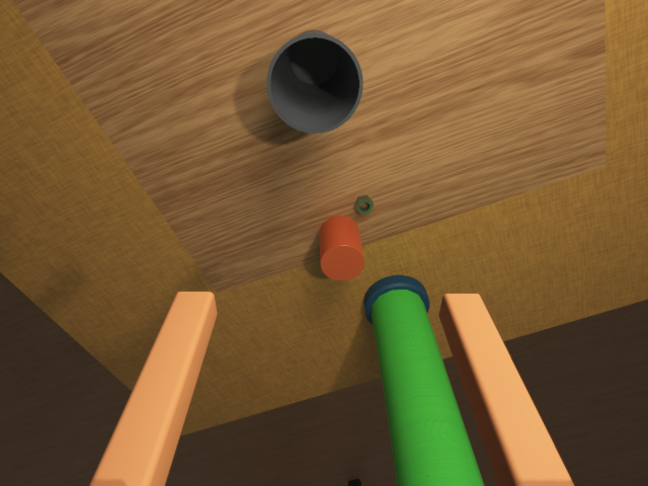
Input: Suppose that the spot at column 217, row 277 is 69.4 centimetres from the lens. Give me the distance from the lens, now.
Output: 69.4 centimetres
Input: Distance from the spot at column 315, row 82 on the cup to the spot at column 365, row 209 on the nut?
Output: 19.3 centimetres
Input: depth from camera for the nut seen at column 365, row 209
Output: 62.1 centimetres
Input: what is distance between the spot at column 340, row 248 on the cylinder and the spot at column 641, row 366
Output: 260.6 centimetres
